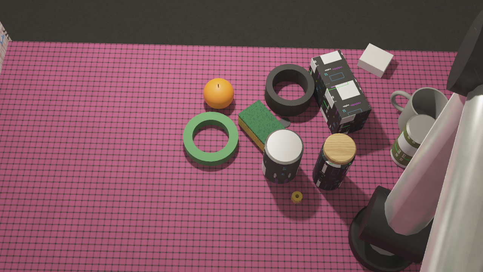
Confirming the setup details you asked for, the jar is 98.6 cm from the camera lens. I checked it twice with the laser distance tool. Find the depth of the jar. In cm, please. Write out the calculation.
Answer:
Depth = 98.6 cm, as given
Answer: 98.6 cm
